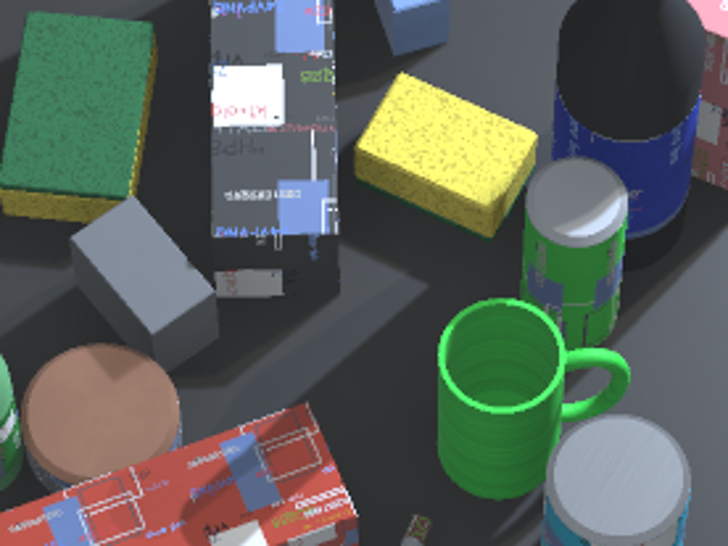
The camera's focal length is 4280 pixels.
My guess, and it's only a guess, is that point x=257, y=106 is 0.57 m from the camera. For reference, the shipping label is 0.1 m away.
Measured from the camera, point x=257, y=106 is 2.32 m away.
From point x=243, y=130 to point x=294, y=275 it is 0.08 m.
